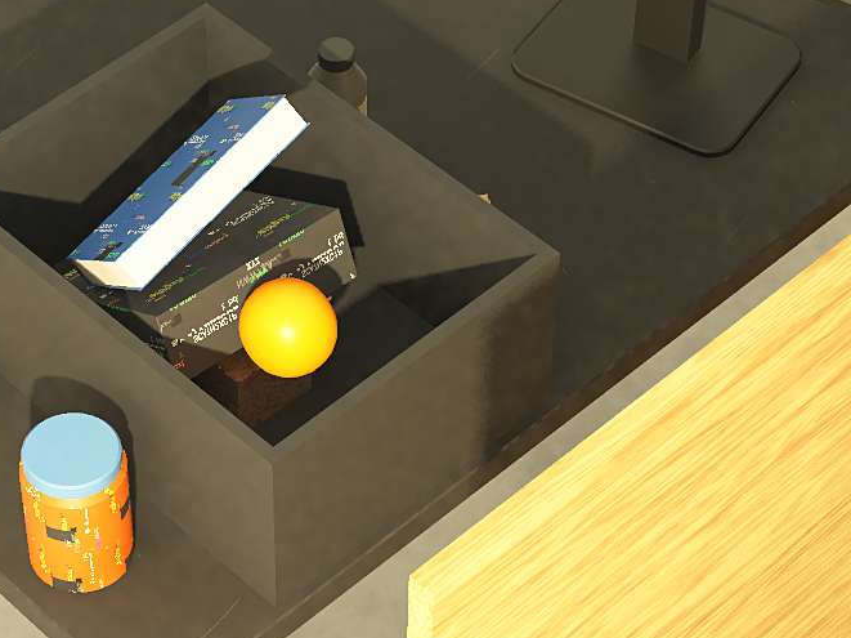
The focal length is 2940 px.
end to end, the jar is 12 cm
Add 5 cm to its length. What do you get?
It works out to 17 cm.
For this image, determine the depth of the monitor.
The camera is 220 cm from the monitor.
